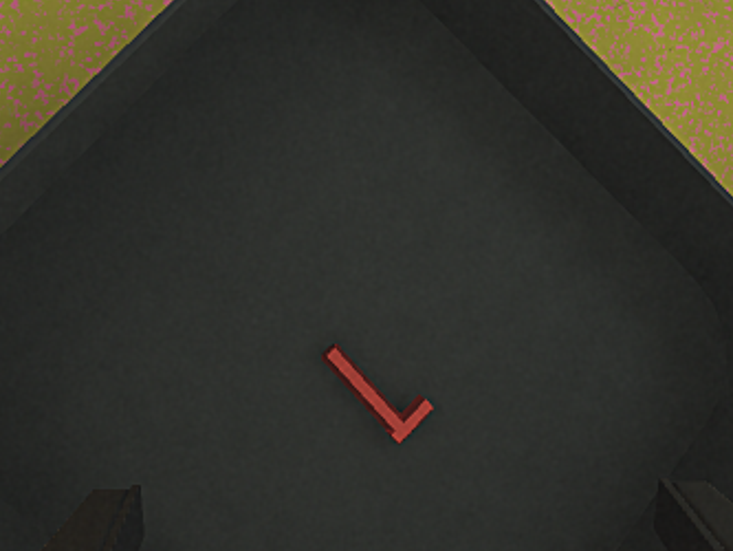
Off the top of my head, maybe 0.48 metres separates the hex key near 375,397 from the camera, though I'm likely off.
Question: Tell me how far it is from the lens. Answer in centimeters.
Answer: About 23.1 cm.

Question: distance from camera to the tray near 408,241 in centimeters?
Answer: It's roughly 24.1 cm from the lens.

